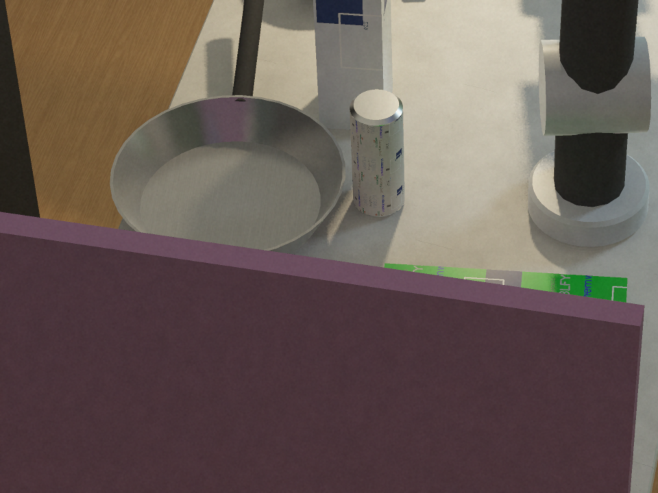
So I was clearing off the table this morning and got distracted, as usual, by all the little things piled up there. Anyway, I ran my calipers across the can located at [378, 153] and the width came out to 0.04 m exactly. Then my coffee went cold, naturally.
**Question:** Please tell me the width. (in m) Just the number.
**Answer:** 0.04

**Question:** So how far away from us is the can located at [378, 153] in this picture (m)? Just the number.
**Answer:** 1.97

